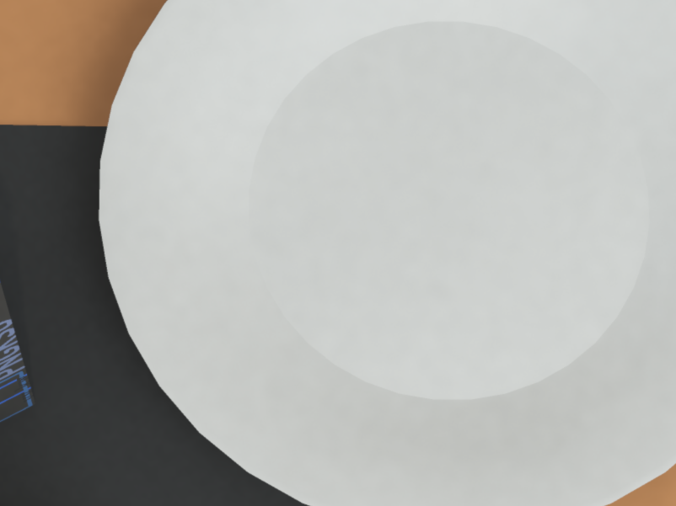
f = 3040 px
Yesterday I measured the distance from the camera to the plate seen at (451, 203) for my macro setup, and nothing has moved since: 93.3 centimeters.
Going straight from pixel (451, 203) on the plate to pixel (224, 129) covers 7.3 centimeters.
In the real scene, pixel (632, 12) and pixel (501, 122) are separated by 5.4 centimeters, point to point.
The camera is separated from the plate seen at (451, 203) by 93.3 centimeters.
